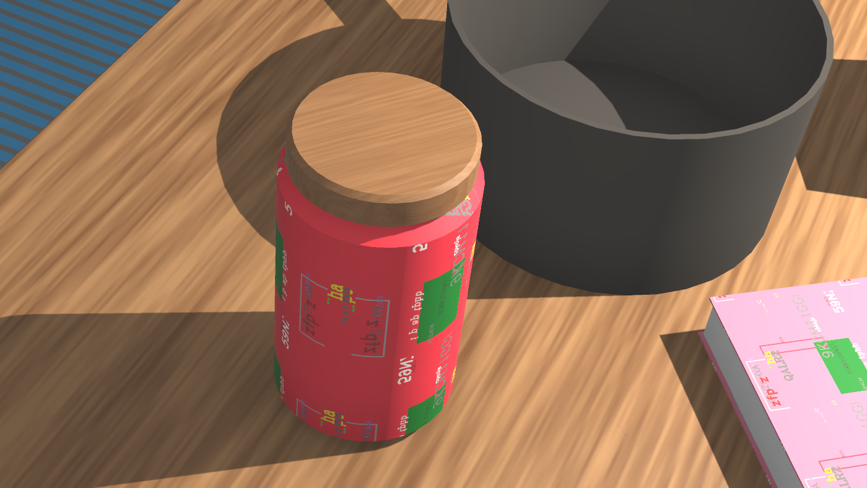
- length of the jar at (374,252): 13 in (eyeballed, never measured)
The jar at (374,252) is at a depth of 19.2 in.
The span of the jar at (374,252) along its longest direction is 5.7 in.
